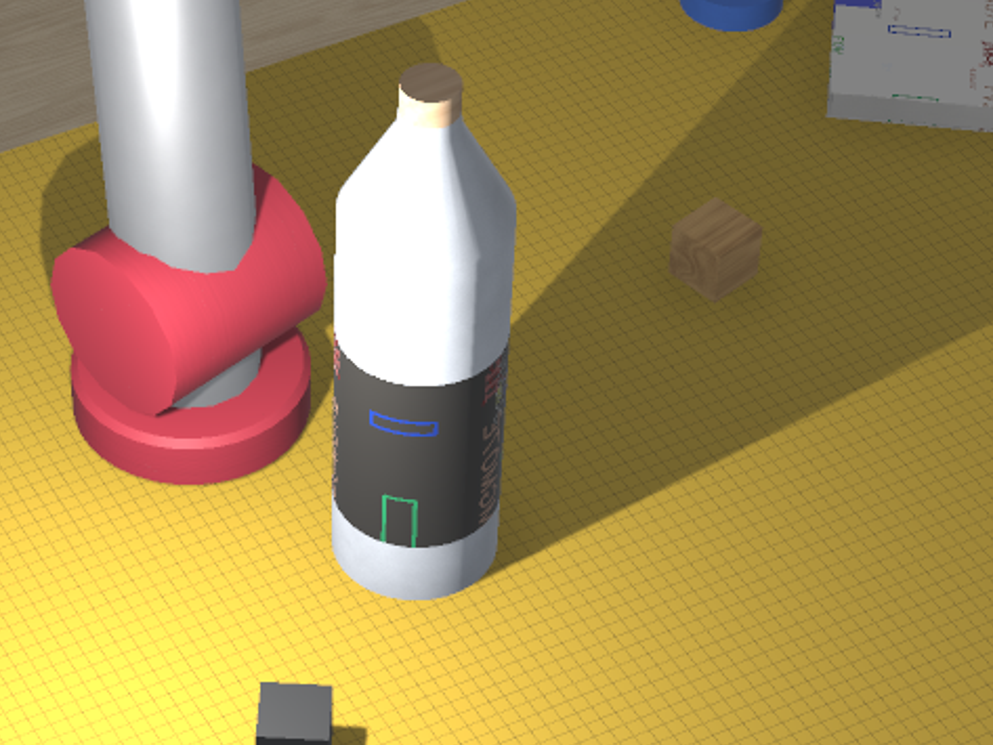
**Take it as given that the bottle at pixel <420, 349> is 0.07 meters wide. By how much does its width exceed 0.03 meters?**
That comes to 0.04 meters.

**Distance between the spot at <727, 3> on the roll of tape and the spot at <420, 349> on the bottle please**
Straight line: 0.45 meters.

